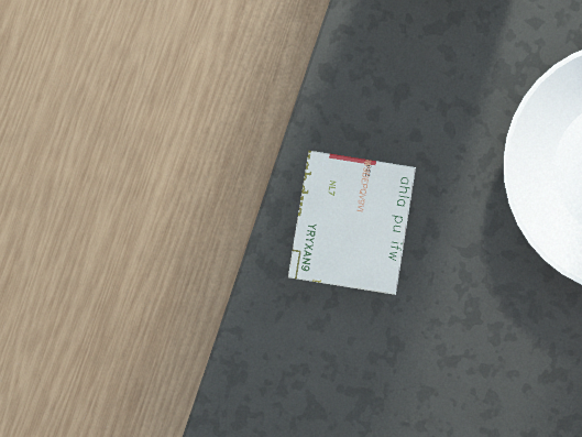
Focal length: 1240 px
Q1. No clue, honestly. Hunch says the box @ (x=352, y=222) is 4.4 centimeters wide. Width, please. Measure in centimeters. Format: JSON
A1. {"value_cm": 6.7}

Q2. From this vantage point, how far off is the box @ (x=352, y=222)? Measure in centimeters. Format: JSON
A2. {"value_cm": 76.7}

